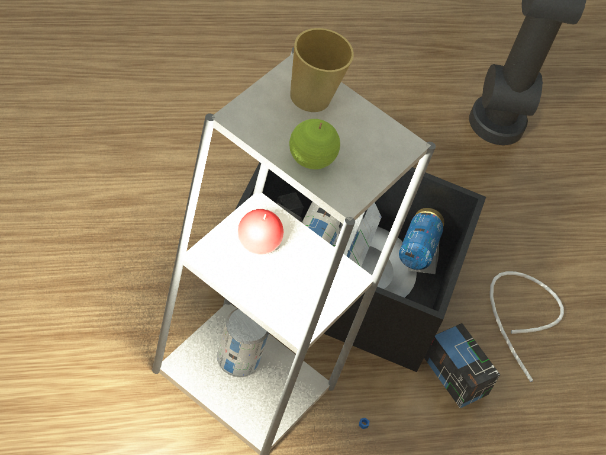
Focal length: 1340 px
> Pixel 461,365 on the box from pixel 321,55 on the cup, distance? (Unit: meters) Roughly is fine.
approximately 0.7 m
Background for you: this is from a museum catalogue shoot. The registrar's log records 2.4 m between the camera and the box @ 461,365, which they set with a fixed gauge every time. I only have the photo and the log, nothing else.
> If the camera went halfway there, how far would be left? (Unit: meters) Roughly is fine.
1.2 m
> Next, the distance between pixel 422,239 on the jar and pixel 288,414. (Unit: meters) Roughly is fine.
approximately 0.4 m
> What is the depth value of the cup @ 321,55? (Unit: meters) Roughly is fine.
approximately 1.9 m
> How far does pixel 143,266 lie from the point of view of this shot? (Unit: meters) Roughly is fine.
approximately 2.5 m
